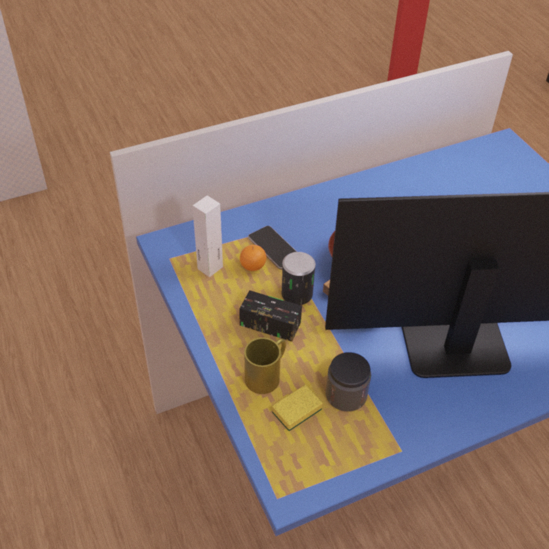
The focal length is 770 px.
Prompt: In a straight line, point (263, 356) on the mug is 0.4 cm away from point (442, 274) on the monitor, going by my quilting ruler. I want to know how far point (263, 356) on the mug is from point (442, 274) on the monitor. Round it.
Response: About 0.4 metres, going by the photo. Is 0.4 cm a typo?

